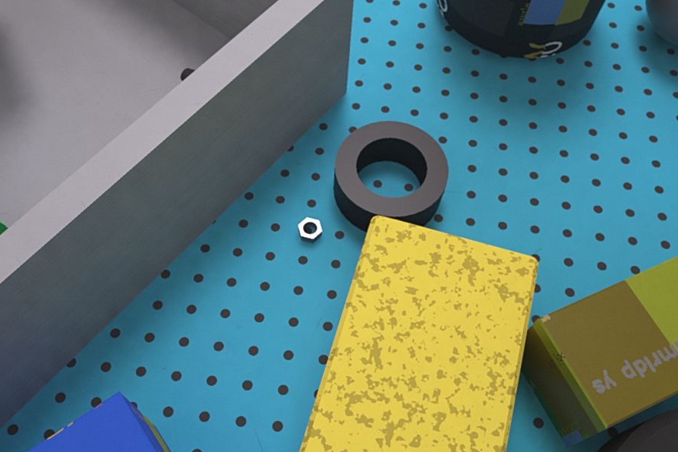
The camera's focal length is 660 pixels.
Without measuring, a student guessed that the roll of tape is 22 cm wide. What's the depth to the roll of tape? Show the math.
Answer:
Actual size ≈ 5.2 cm
Edges: (334, 180), (448, 169)
Apparent size = √((448 - 334)² + (180 - 169)²) = 115 px
Depth = focal length · actual size / apparent size = 660 · 5.2 / 115 = 29.8 cm
